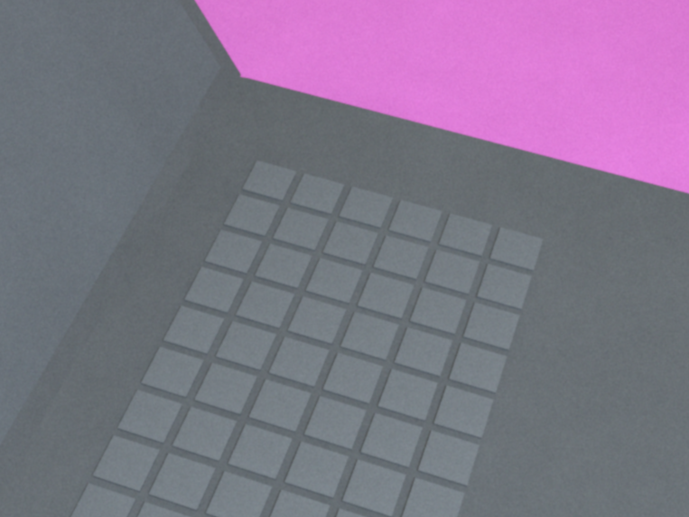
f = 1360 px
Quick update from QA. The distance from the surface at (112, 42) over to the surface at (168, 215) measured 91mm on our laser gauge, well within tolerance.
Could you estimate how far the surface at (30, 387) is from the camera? Approximately 600mm
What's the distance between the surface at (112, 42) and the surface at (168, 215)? 91mm
